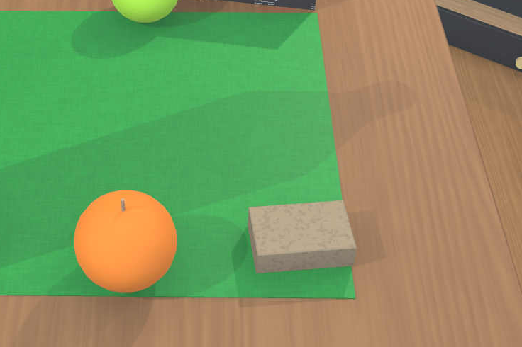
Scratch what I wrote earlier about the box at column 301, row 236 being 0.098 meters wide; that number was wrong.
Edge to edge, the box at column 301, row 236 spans 0.047 meters.
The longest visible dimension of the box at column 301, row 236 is 0.07 meters.
